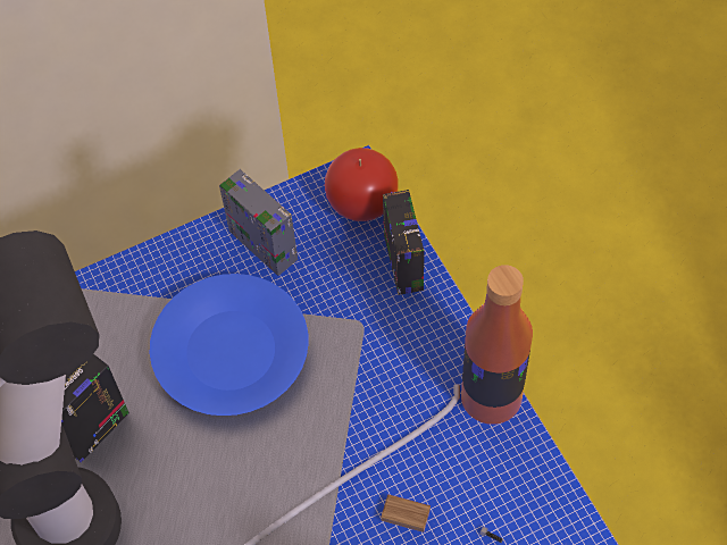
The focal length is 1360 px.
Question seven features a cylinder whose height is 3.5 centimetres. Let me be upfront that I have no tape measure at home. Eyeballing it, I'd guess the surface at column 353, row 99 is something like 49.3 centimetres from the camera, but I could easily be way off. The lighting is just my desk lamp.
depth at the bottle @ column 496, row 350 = 120.1 centimetres
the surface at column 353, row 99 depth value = 228.7 centimetres
